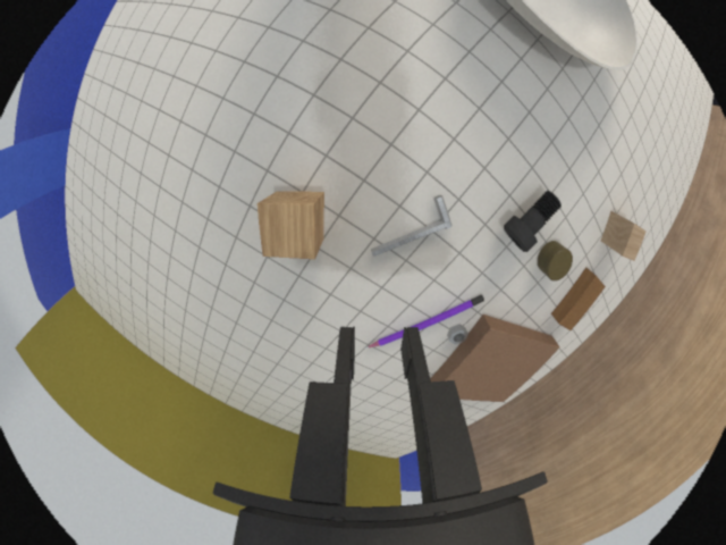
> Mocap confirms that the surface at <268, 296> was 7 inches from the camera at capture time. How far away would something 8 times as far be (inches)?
It works out to 56 inches.
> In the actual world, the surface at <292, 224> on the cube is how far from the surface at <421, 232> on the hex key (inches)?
3 inches
